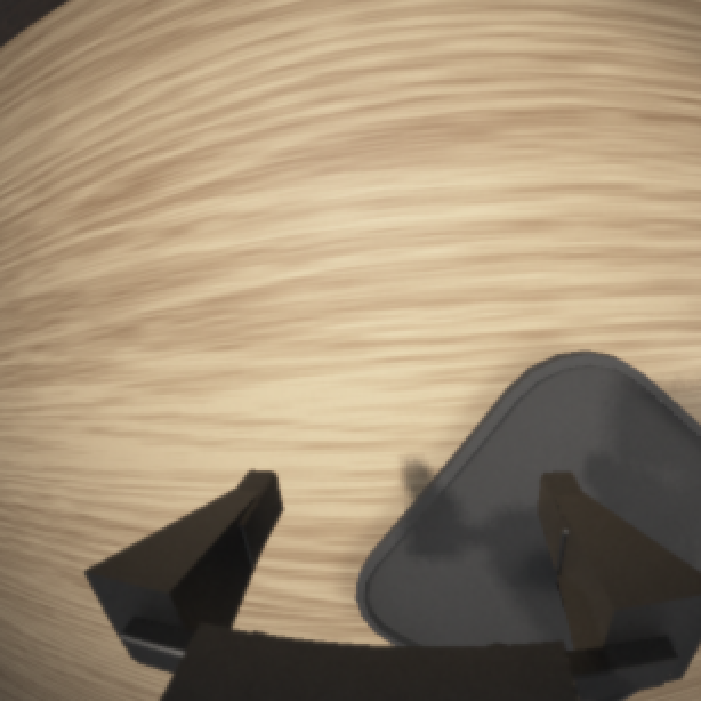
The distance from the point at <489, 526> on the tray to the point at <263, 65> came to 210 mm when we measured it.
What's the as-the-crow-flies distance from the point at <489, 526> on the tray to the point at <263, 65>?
210 mm
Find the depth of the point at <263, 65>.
159 mm
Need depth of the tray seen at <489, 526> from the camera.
172 mm
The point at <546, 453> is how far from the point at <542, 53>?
155 mm
